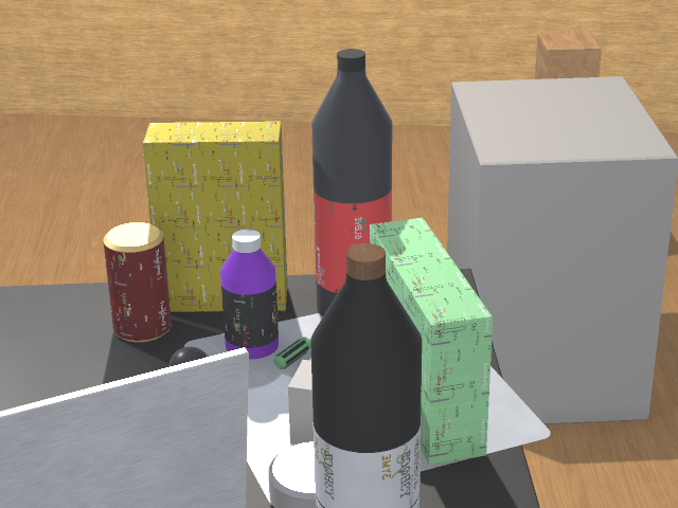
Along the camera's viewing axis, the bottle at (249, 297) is 55.3 in out.
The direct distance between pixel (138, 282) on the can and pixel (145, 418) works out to 16.1 in.
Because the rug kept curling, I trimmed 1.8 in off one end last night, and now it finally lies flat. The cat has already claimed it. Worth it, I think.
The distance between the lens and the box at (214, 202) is 57.8 in.
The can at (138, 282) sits 56.6 in from the camera.
